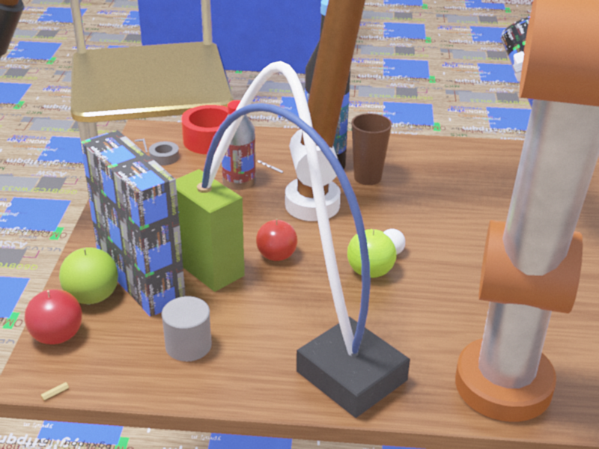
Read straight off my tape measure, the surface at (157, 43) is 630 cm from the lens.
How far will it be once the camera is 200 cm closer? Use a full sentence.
It works out to 430 cm.
